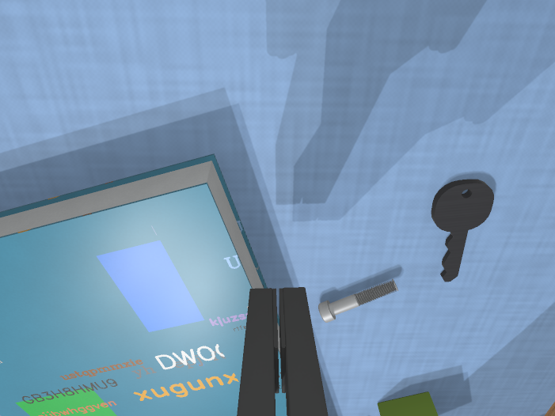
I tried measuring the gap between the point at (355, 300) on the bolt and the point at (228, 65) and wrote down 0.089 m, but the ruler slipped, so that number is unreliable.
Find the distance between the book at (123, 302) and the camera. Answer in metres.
0.146 m
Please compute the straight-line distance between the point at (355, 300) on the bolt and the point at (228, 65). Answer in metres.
0.113 m
